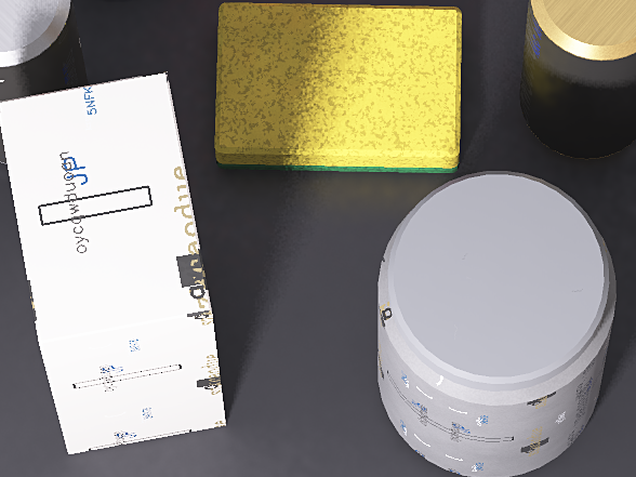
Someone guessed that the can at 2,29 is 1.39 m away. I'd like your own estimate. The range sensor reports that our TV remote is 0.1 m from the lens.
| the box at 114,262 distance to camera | 1.67 m. |
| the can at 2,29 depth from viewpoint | 1.73 m. |
